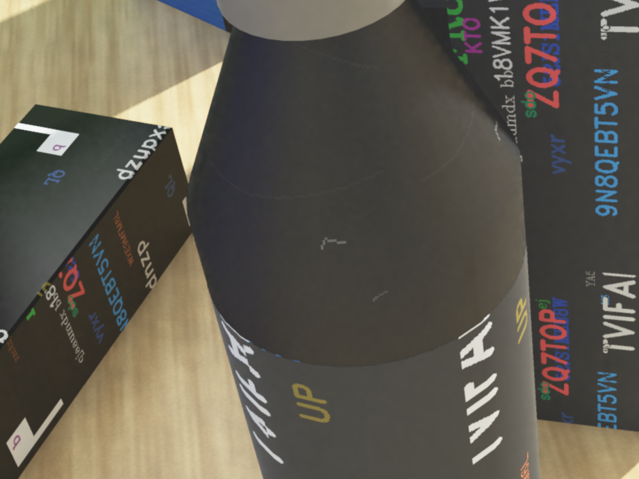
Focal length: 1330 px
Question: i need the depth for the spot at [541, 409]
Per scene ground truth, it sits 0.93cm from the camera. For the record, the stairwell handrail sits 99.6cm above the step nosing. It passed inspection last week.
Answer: About 32cm, going by the photo. Is 0.93cm a typo?

